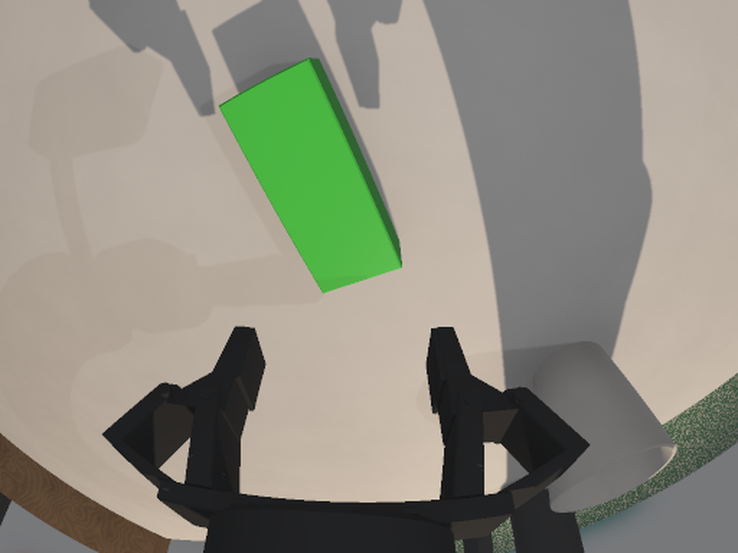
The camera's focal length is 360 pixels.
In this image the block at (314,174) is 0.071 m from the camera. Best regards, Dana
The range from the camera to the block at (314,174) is 0.071 m.
